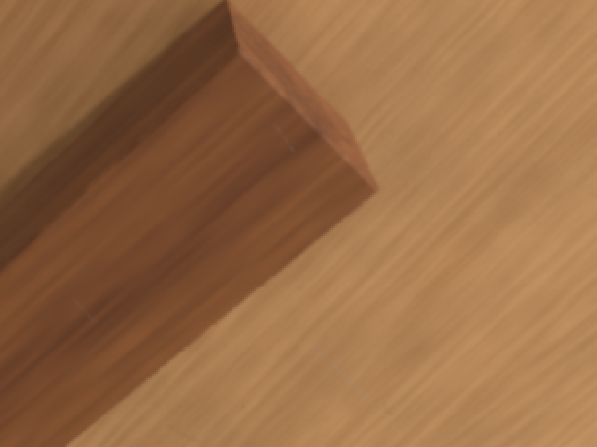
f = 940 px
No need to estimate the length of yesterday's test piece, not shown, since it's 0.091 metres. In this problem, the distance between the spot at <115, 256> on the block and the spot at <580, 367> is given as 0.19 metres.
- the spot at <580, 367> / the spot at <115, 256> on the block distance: 0.19 metres
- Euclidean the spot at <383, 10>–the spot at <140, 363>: 0.127 metres
